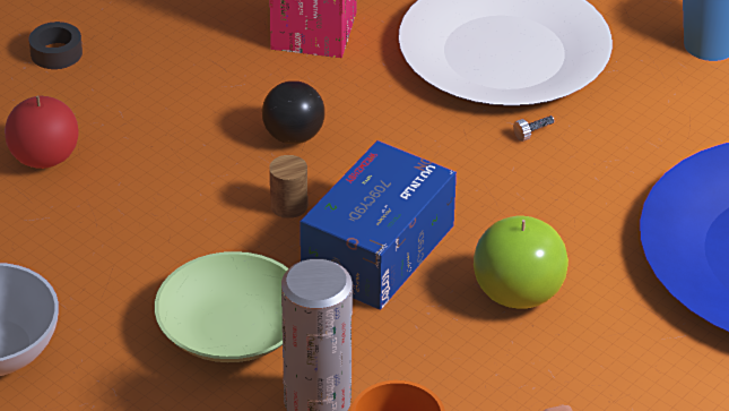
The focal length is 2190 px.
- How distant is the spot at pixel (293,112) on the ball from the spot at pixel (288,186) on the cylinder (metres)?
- about 0.09 meters
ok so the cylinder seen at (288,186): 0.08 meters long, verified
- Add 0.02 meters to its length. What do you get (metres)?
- 0.1 meters
